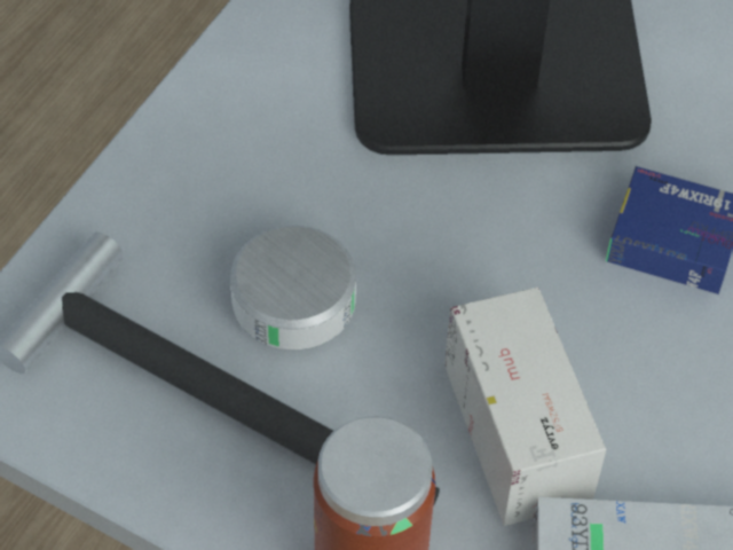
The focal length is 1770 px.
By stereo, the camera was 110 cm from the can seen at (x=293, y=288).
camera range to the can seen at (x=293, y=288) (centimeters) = 110
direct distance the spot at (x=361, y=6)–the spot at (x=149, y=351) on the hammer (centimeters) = 32.9
